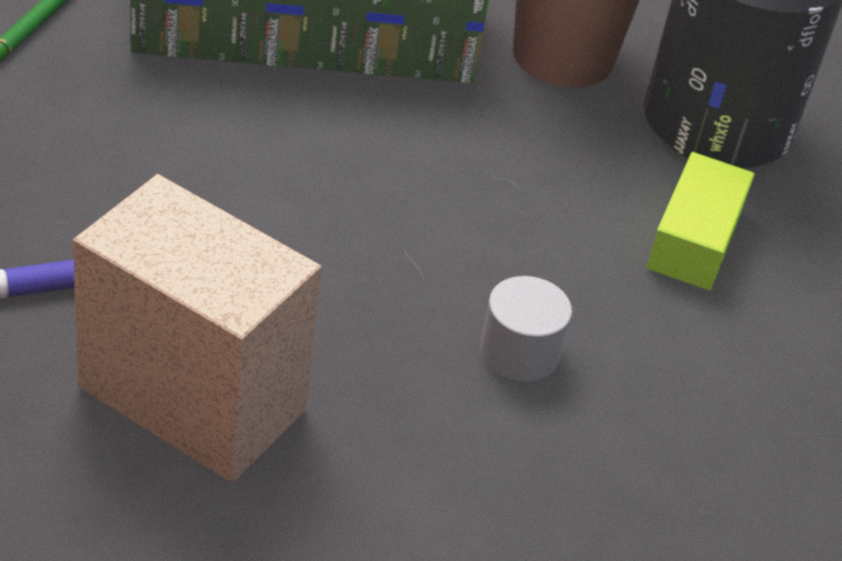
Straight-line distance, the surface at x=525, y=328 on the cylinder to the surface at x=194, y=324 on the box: 15.8 centimeters.
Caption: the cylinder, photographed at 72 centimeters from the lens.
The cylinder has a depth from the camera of 72 centimeters.
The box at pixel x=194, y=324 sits 63.2 centimeters from the camera.
